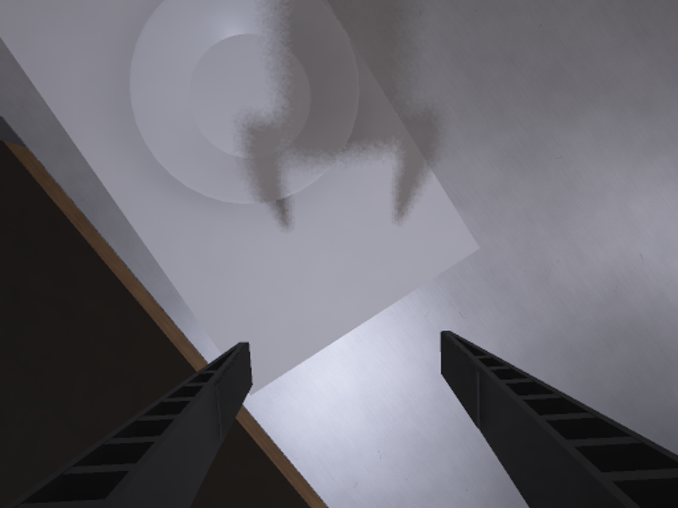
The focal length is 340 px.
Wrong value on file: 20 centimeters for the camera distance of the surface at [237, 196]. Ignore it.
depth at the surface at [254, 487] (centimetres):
78
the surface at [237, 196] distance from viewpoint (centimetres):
24
